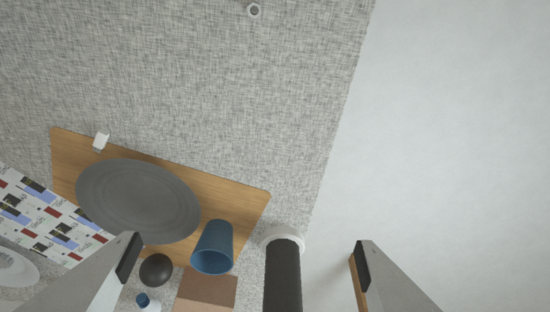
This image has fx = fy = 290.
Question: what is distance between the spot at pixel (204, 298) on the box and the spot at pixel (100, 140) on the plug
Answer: Roughly 38.7 cm.

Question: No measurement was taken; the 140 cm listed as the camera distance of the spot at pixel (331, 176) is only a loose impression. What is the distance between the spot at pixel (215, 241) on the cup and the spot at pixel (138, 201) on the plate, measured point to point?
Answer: My estimate is 16.2 cm.

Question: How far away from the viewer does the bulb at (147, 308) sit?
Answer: Roughly 70.4 cm.

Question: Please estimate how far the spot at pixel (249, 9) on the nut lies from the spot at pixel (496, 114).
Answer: About 125 cm, straight-line.

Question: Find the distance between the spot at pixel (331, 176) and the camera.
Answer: 137.5 cm, roughly.

